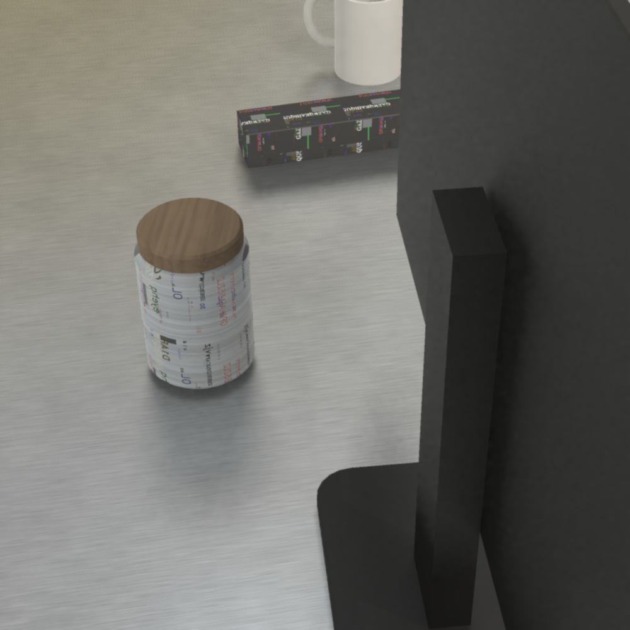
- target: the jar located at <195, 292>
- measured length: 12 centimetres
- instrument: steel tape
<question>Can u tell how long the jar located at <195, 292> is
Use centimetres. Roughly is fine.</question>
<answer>It's 12 centimetres long.</answer>
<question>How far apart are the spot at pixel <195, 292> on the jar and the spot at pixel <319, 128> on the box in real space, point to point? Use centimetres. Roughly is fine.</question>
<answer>I get 29 centimetres.</answer>
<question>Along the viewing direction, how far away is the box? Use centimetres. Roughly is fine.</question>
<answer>Depth: 103 centimetres.</answer>
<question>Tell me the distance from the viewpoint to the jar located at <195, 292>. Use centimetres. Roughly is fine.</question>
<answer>The depth is 78 centimetres.</answer>
